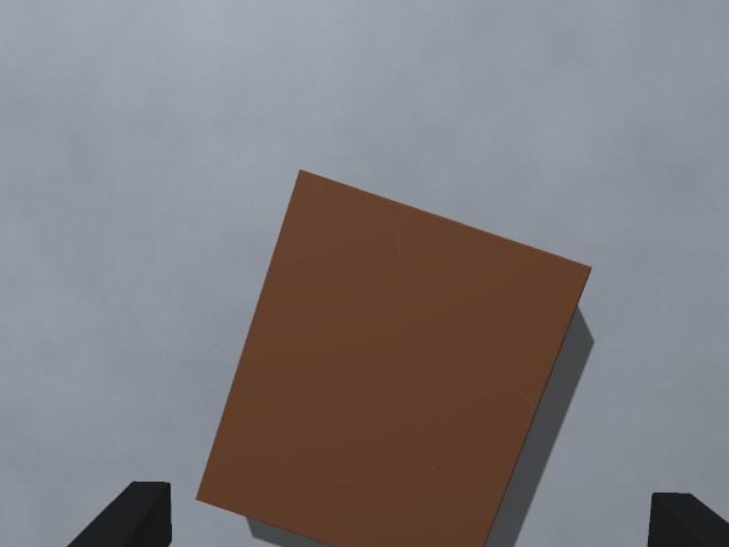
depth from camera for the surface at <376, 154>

180 mm.

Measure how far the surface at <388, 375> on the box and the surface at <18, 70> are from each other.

178 mm.

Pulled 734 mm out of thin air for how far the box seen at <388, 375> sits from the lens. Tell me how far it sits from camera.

157 mm.

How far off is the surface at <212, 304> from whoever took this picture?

189 mm.

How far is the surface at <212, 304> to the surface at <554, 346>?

125 mm.

